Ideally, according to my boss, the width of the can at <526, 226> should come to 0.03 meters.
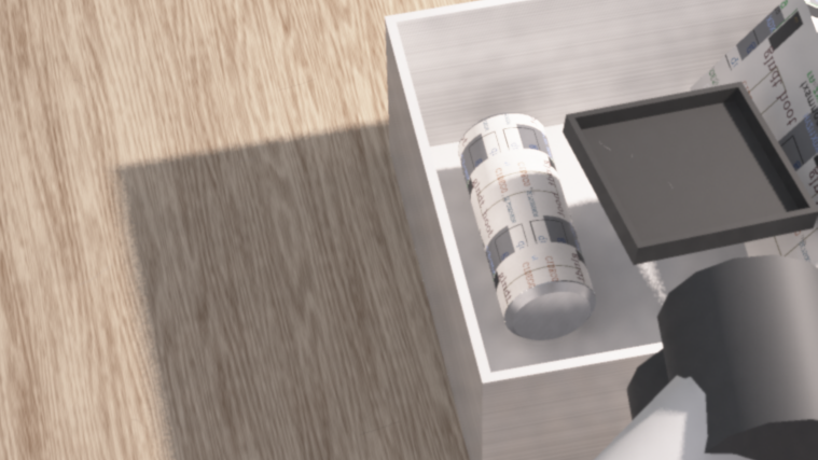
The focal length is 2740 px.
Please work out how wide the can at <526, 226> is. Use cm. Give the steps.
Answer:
Distance from the camera: about 156.9 cm
Opposite edges: (482, 238), (569, 213)
Size in pixels = sqrt((569 - 482)^2 + (238 - 213)^2) = 91 px
Physical size = distance from the camera * size in pixels / focal length = 156.9 * 91 / 2740 = 5.2 cm
